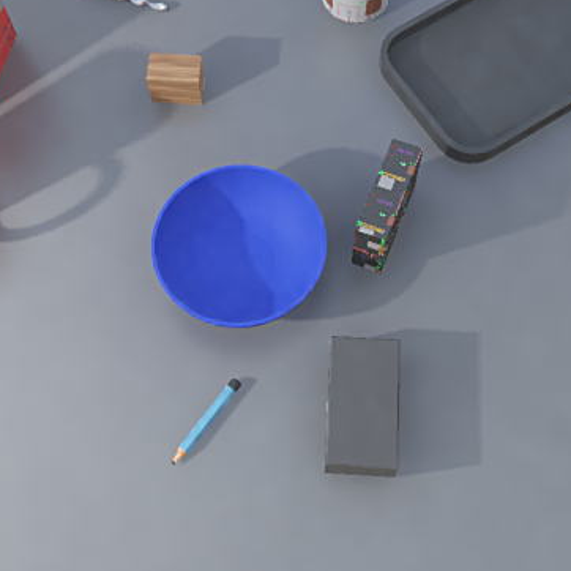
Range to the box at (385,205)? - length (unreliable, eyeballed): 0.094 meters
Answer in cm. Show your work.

Real size ~ 11.1 cm
Opposite edges: (362, 265), (409, 145)
Size in the image = sqrt((409 - 362)**2 + (265 - 145)**2) = 129 px
Focal length ~ 1070 px
Distance from the camera = focal length * real size / size in the image = 1070 * 11.1 / 129 = 92.1 cm
